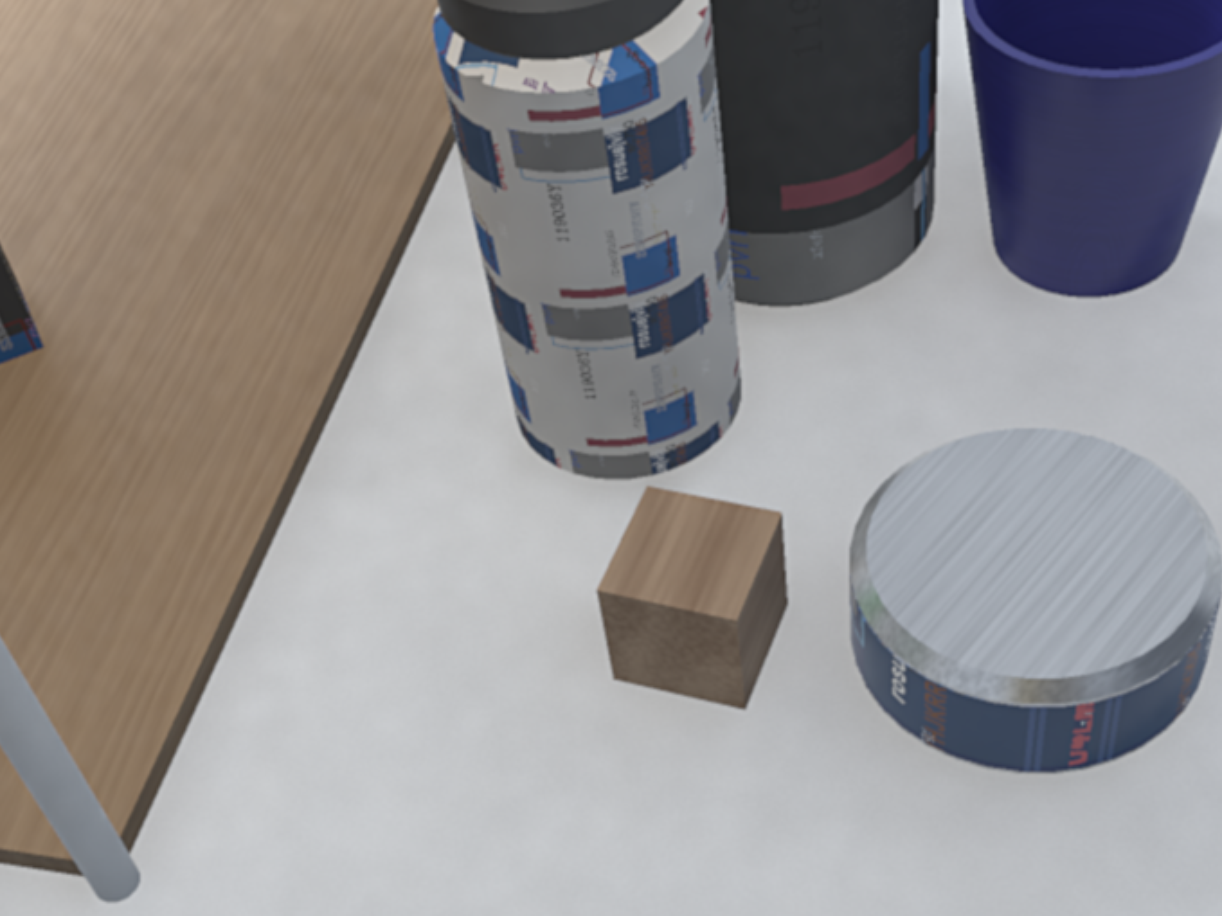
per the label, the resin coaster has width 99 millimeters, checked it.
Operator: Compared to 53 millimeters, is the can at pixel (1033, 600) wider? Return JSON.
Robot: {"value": true}
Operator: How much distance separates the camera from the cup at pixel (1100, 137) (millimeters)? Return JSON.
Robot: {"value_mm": 477}
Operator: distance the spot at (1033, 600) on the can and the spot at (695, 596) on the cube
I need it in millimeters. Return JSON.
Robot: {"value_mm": 77}
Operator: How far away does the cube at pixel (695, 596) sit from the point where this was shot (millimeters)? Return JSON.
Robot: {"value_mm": 432}
